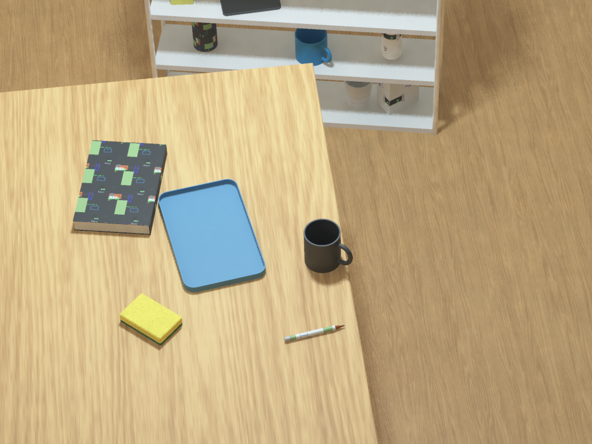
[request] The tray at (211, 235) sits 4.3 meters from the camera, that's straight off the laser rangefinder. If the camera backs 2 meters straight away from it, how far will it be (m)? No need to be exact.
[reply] 6.3 meters
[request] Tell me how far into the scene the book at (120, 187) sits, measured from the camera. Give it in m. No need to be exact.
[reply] 4.4 meters
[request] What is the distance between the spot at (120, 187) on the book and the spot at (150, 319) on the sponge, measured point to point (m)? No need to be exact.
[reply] 0.4 meters
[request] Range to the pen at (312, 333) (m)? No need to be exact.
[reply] 4.1 meters
